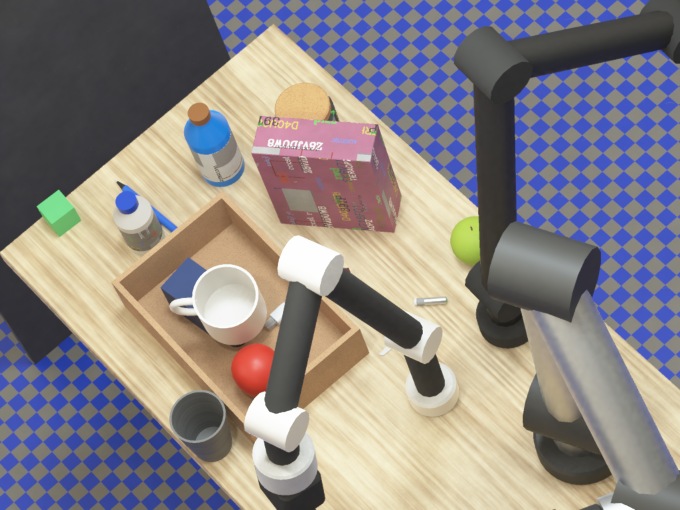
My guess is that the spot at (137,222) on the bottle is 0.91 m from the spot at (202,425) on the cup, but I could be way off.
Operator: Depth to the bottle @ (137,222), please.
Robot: I'd say 3.58 m.
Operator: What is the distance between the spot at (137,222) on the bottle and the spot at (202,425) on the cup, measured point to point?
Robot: Just about 0.3 m.
